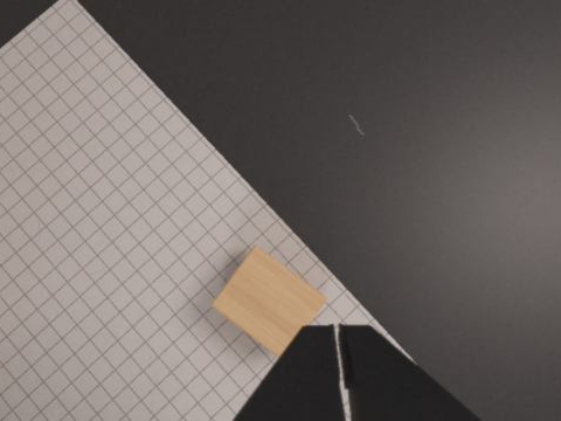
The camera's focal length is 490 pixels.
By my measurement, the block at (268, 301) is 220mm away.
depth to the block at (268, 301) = 220mm
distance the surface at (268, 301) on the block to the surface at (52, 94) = 165mm
